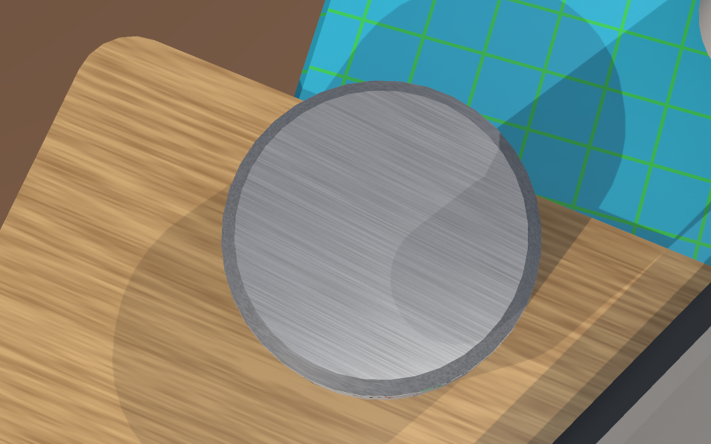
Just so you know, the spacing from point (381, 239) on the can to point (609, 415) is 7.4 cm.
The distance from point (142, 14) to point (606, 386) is 94.8 cm.
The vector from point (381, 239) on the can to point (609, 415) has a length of 7.4 cm.
